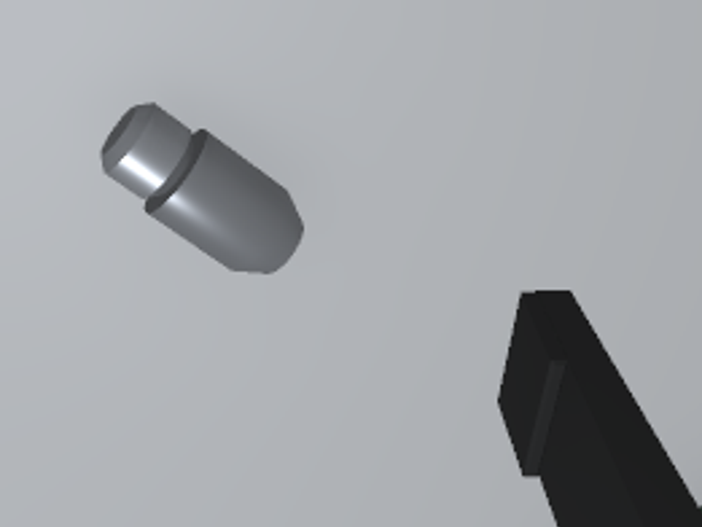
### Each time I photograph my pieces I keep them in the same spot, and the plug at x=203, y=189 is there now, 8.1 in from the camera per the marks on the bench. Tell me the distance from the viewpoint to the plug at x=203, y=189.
8.1 in from the camera.

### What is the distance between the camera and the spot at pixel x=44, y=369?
It's 10.5 in away.

